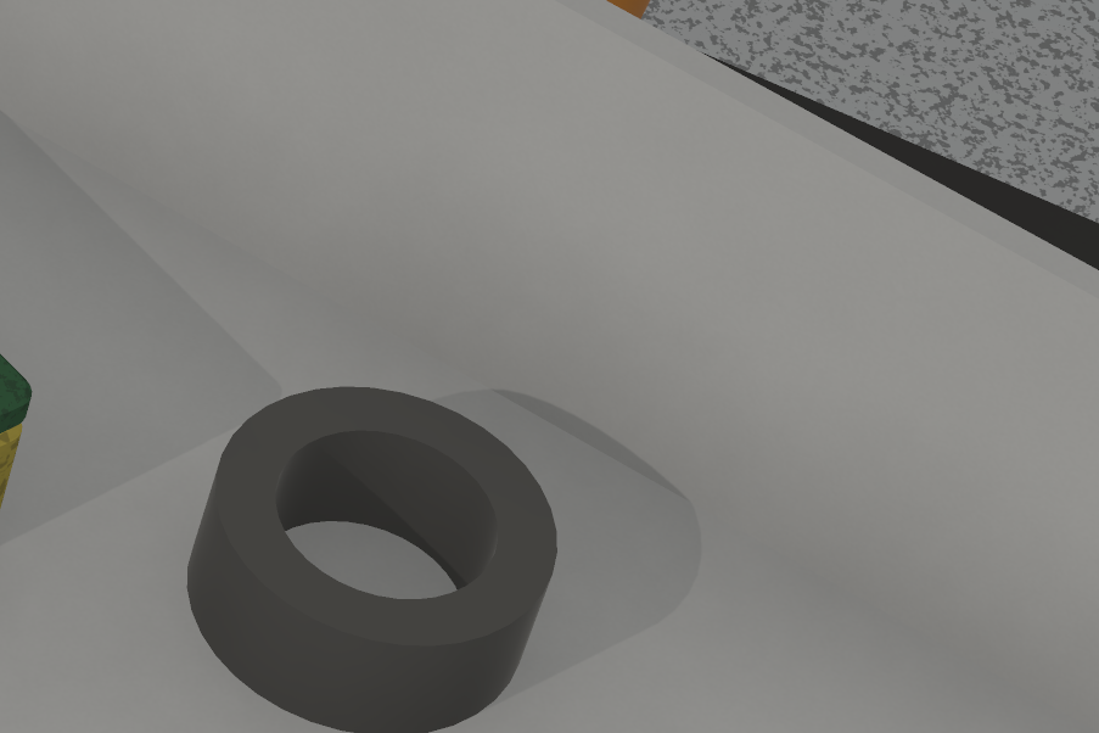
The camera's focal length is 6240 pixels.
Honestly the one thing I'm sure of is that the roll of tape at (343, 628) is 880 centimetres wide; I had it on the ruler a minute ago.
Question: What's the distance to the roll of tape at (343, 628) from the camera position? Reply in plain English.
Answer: 85.5 centimetres, roughly.

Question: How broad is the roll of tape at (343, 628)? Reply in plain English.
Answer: That 880 centimetres doesn't fit this picture. I'd estimate 4.8 centimetres.

